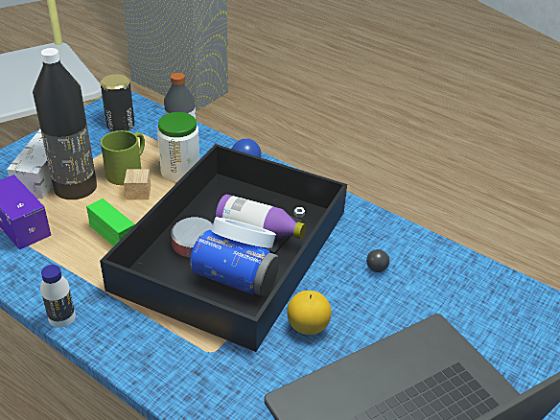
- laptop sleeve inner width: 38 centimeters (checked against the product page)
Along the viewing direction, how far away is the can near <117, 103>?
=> The camera is separated from the can near <117, 103> by 155.7 centimeters.
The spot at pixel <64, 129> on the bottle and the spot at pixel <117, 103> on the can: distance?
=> The spot at pixel <64, 129> on the bottle and the spot at pixel <117, 103> on the can are 26.7 centimeters apart.
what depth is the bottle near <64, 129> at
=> Seen from the camera, the bottle near <64, 129> lies at a depth of 130.9 centimeters.
